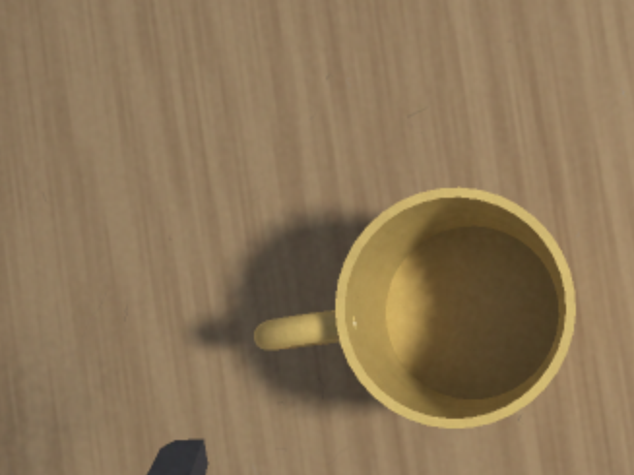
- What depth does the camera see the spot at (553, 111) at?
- 42 centimeters
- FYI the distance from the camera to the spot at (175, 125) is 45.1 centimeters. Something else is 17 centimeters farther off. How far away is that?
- 62.1 centimeters
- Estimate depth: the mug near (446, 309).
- 41.7 centimeters
